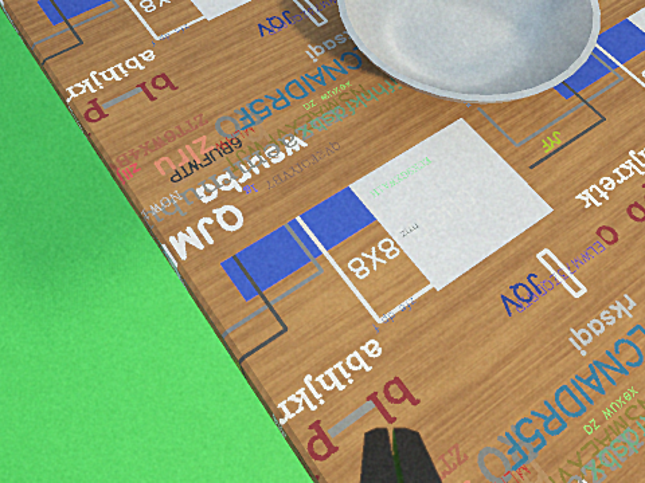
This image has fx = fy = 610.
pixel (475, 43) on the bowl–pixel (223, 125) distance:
116 mm.
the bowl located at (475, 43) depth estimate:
270 mm.
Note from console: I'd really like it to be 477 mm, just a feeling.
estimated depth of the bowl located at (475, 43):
270 mm.
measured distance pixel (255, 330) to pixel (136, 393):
793 mm.
